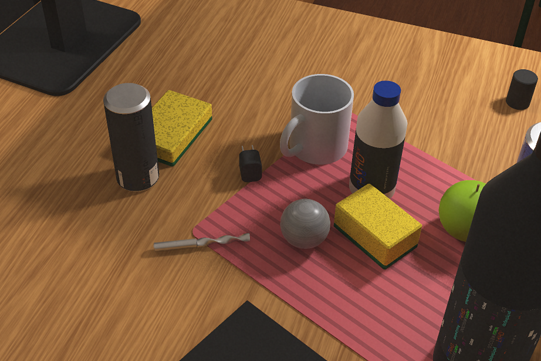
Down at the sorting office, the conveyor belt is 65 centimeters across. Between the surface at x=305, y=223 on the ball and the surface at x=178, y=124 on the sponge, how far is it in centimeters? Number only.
24.6
